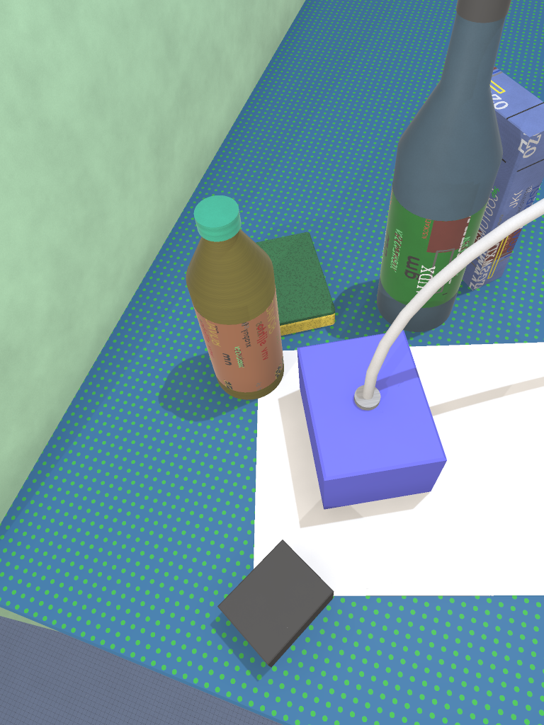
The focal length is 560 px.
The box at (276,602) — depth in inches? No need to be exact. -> roughly 16 inches
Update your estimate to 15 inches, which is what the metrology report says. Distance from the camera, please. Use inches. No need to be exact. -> 15 inches
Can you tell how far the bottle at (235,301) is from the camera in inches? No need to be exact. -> roughly 15 inches
